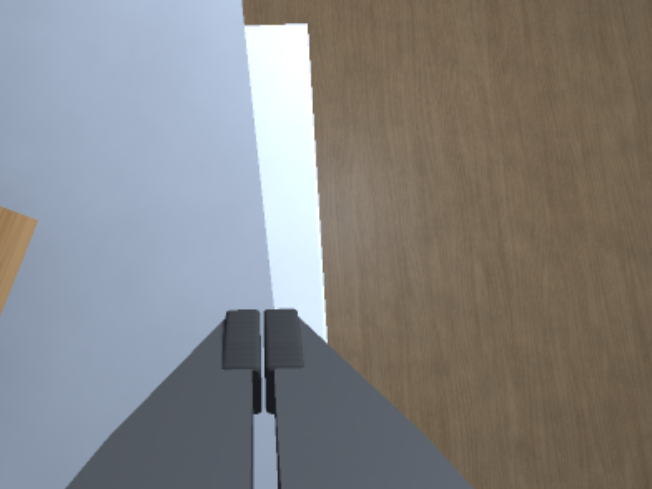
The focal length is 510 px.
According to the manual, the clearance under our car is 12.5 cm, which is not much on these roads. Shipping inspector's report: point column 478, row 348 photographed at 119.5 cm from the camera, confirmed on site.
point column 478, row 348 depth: 119.5 cm.
